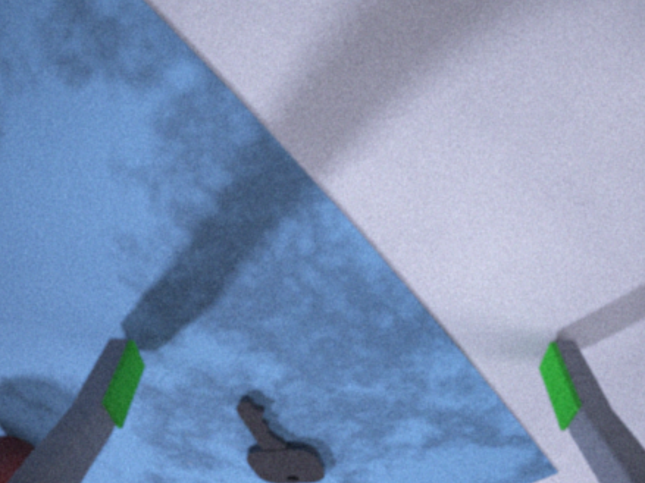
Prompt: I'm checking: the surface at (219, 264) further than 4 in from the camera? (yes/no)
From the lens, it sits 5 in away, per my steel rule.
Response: Yes

